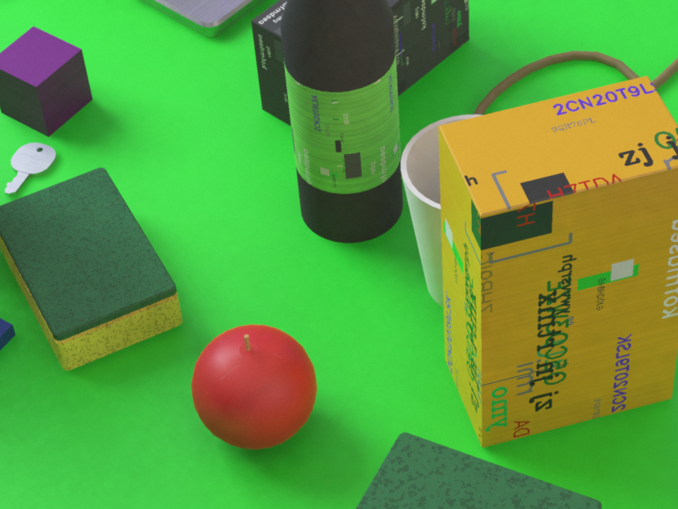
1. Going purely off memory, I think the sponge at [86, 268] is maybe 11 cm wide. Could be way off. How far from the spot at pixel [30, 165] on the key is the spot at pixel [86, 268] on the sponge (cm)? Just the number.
12.9
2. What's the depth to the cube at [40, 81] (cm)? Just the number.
109.3
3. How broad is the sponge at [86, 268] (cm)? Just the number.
7.4
